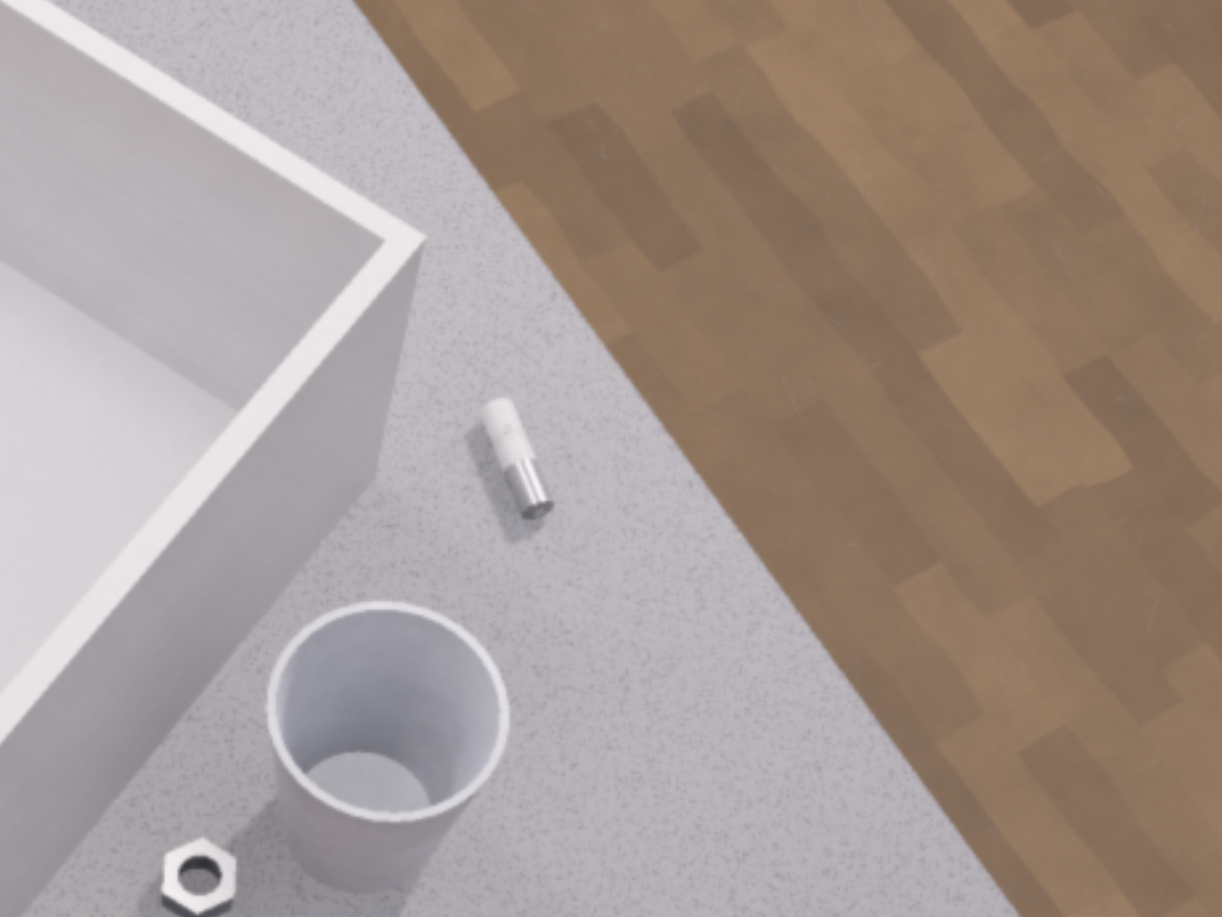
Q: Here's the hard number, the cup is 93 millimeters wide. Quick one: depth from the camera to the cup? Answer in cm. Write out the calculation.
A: Actual size = 9.3 cm (from the question)
Edge pixels: (271, 747), (502, 747)
Size in pixels = 502 − 271 = 231 px
Focal length ≈ 2970 px
Depth = focal length × actual size / size in pixels = 2970 × 9.3 / 231 = 119.6 cm
